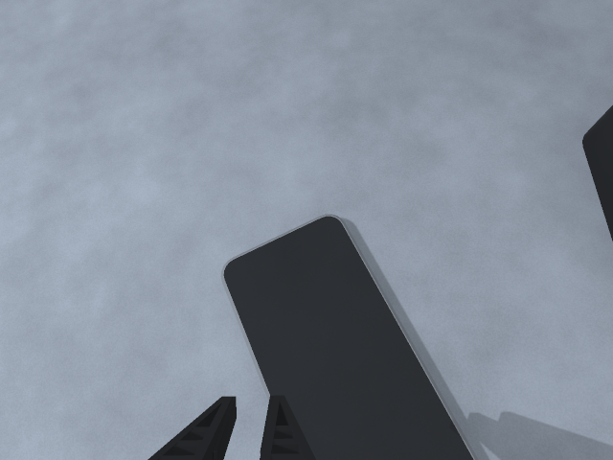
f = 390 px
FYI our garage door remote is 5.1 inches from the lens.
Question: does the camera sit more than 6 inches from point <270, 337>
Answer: yes

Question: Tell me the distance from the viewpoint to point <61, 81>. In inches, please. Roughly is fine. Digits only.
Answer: 11

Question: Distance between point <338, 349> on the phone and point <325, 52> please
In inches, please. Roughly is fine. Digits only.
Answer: 8

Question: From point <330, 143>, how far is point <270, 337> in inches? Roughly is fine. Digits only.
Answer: 5

